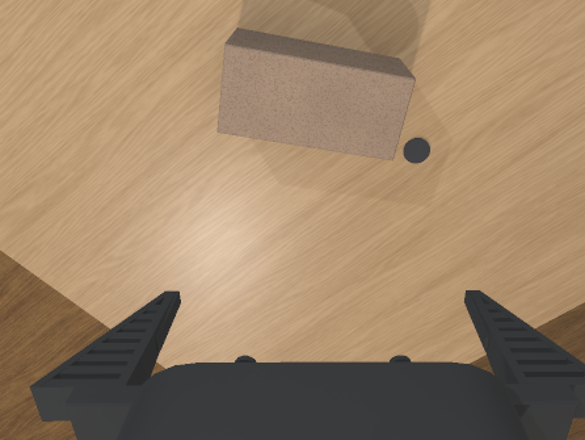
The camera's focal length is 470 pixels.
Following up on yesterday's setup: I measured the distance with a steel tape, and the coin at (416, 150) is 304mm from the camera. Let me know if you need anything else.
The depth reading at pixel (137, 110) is 298mm.
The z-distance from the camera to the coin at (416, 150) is 304mm.
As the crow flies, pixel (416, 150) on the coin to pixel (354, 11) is 96mm.
